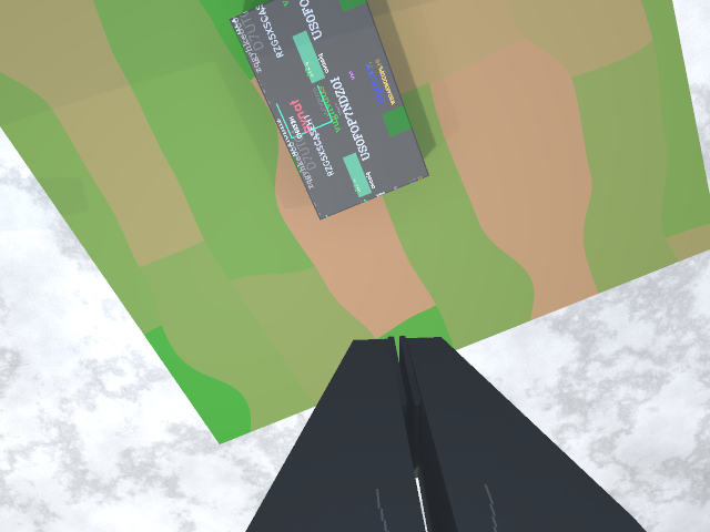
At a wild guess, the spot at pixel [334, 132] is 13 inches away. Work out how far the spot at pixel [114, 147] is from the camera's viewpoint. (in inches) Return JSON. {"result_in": 12}
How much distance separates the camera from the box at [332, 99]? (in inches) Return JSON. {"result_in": 11}
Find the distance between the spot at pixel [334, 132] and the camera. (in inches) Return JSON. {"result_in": 11}
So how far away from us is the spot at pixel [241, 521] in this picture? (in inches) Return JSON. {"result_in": 17}
